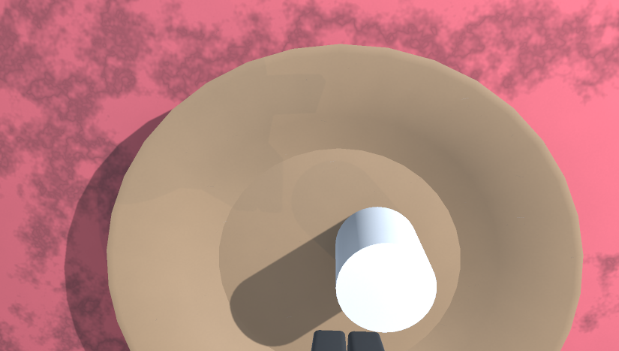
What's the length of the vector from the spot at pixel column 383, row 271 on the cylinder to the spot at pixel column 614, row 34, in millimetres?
129mm

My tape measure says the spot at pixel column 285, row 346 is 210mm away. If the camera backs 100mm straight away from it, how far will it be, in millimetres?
310mm

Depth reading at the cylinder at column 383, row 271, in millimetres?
156mm

